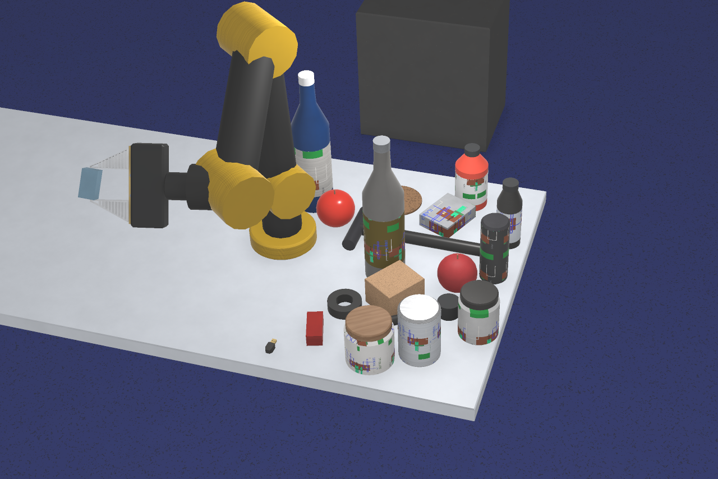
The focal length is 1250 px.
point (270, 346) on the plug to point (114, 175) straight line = 0.65 m
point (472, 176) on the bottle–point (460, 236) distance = 0.12 m
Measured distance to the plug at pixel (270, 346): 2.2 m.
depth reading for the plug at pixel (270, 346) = 2.2 m
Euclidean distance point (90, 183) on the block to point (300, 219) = 0.47 m
